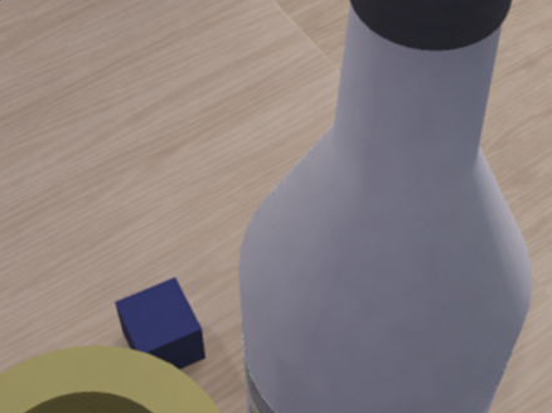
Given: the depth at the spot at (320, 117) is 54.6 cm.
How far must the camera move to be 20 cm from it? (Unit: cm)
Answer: It works out to 34.6 cm.
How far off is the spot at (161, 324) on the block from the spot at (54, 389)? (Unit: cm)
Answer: It comes to 5.7 cm.
